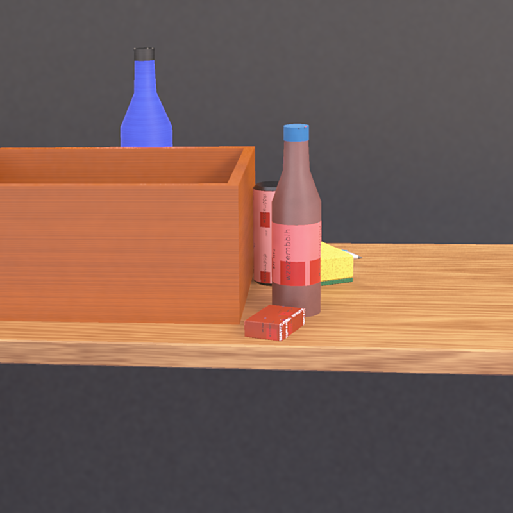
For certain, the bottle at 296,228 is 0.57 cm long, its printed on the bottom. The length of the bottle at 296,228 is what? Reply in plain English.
About 22 cm, going by the photo. Is 0.57 cm a typo?
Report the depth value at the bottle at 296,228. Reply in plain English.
159 cm from the camera.
